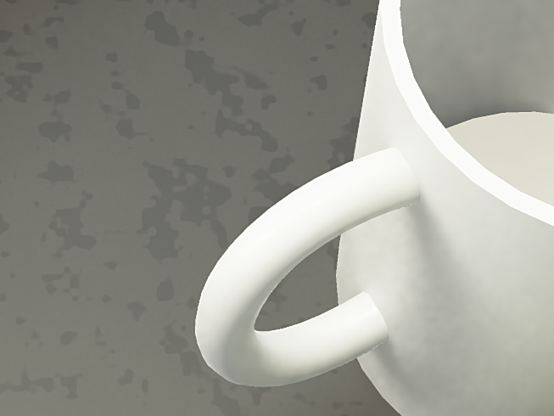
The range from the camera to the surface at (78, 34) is 469 millimetres.
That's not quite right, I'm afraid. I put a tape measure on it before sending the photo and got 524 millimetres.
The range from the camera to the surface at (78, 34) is 524 millimetres.
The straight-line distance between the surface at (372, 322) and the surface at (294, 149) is 66 millimetres.
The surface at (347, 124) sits 517 millimetres from the camera.
